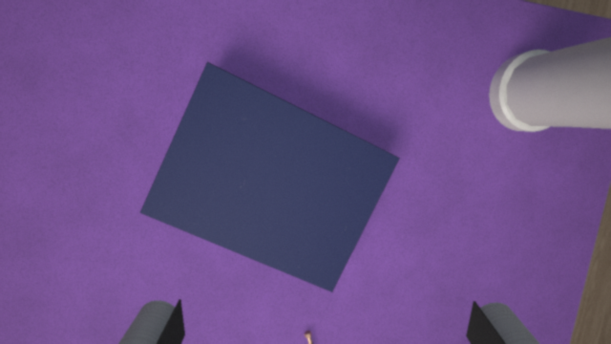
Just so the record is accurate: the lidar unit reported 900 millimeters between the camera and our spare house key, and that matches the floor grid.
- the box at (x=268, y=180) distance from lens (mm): 330
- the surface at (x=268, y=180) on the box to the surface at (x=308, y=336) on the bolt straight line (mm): 203
